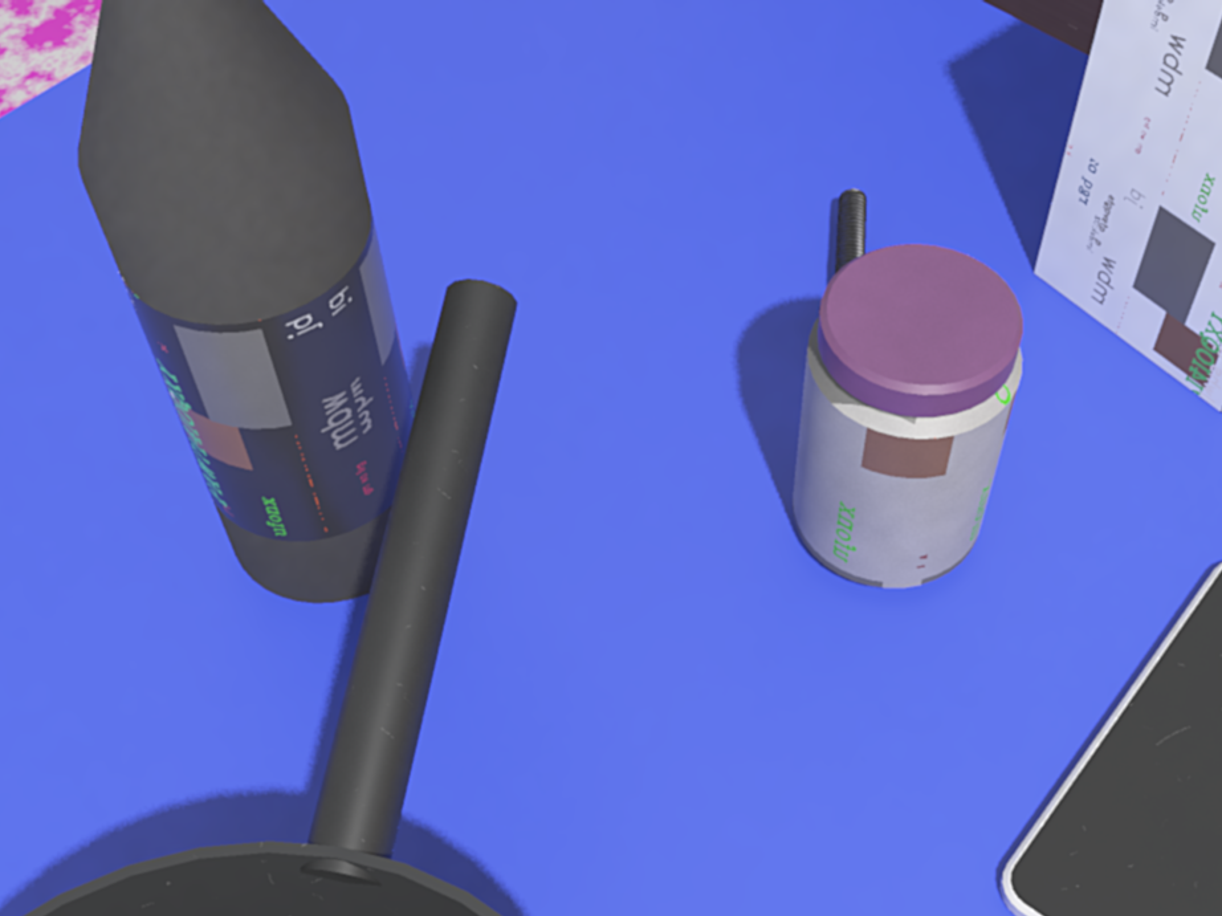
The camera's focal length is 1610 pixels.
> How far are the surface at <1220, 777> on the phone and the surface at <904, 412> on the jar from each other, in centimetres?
15.8
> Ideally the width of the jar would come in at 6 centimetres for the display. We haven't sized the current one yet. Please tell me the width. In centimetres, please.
6.5
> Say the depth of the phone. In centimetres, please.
51.2
